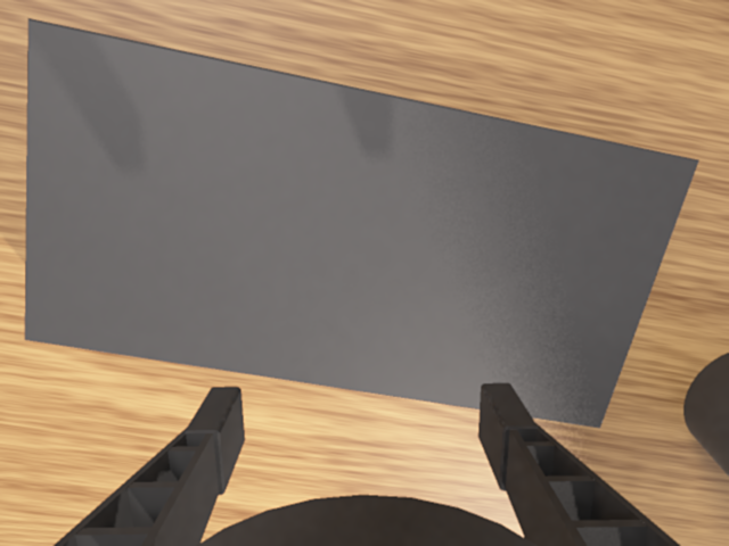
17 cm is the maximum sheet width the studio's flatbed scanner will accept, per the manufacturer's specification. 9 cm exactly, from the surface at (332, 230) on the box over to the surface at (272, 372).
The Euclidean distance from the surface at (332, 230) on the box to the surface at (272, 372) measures 9 cm.
